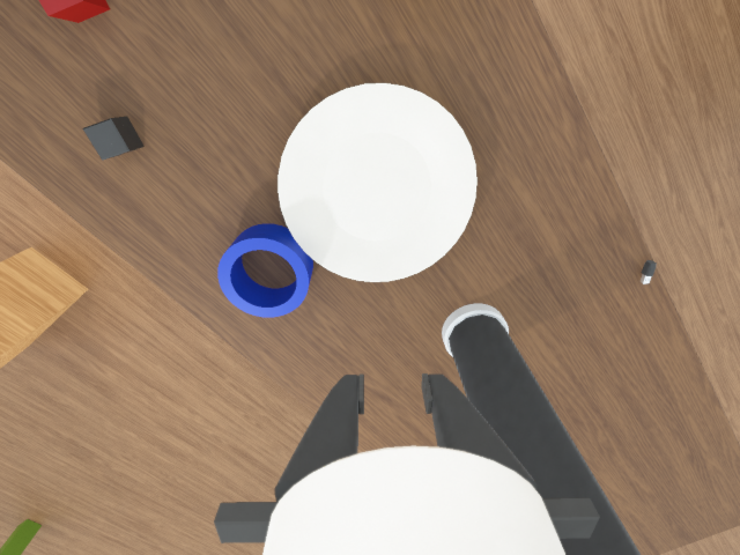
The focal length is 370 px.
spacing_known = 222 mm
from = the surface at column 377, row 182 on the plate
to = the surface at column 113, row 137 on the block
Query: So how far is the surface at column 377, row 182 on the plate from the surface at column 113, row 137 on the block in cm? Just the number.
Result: 22.2
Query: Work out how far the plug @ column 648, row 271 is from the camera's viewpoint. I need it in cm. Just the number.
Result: 39.1
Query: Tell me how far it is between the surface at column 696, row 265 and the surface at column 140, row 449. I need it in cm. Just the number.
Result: 217.9
